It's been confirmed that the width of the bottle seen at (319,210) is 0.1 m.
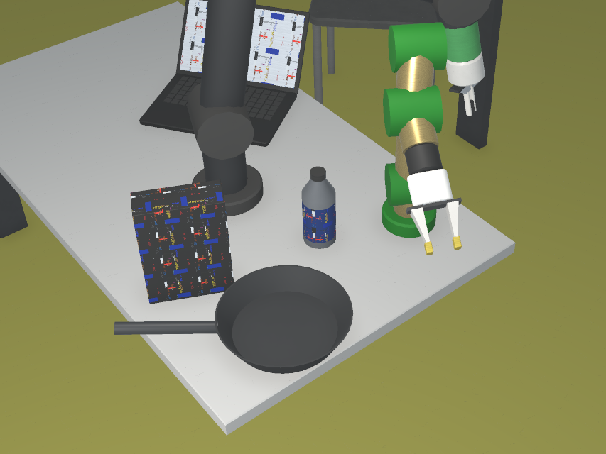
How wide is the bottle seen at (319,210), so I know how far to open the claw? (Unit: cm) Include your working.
Actual size ~ 10.0 cm (given)
Answer: 10.0 cm
